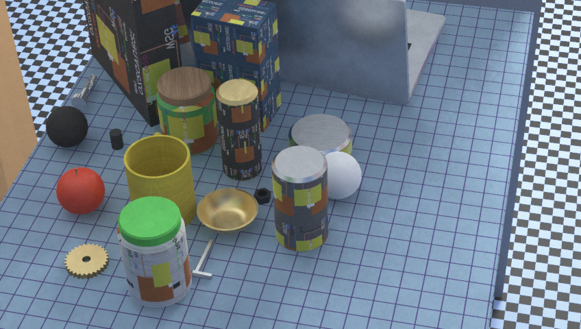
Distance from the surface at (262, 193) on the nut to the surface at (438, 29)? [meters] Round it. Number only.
0.4
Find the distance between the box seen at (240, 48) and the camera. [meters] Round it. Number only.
1.5
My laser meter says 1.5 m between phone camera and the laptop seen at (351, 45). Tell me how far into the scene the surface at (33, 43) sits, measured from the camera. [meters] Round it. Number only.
3
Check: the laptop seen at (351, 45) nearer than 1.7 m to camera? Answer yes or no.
yes
